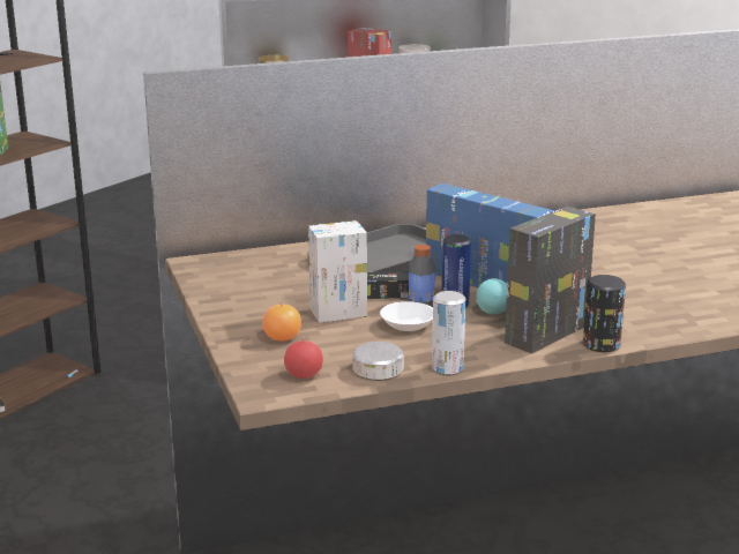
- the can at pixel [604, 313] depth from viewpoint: 2.02 metres.
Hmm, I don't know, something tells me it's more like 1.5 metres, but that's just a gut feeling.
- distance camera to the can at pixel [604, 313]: 2.02 metres.
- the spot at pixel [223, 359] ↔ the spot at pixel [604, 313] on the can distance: 0.66 metres.
